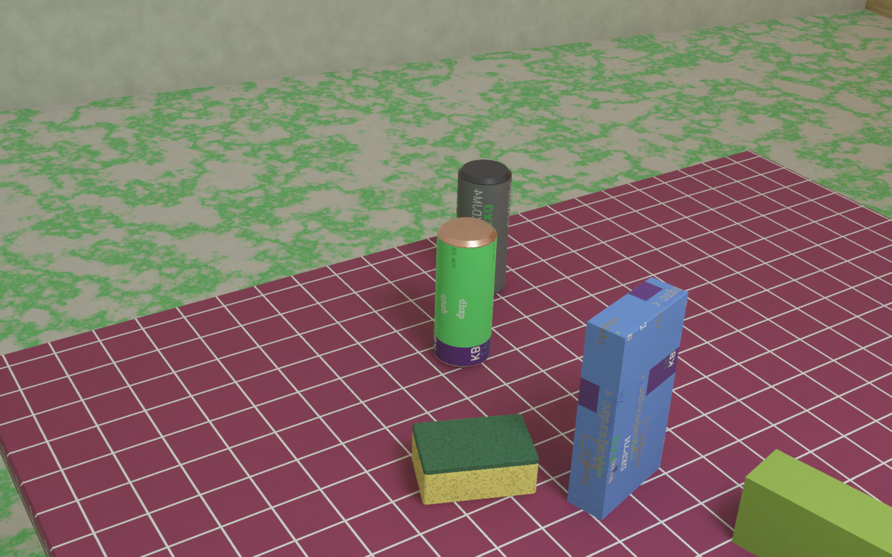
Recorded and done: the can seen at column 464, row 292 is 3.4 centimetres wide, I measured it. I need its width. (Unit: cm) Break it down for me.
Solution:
Physical size = 3.4 cm (as stated)
So the width is 3.4 cm.
